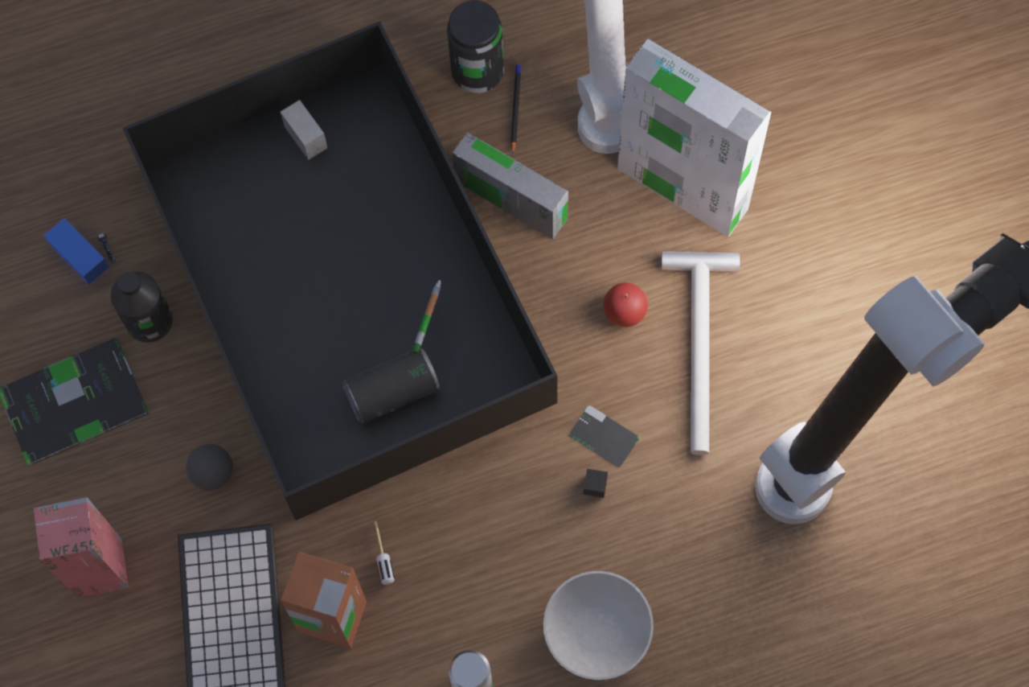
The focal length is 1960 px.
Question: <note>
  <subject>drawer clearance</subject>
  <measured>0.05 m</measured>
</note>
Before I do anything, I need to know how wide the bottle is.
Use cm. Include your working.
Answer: Depth ≈ 270.2 cm
Edge pixels: (119, 317), (163, 295)
Span in the image = √((163 - 119)² + (317 - 295)²) = 49 px
Actual span = depth · span in the image / focal length = 270.2 · 49 / 1960 = 6.8 cm
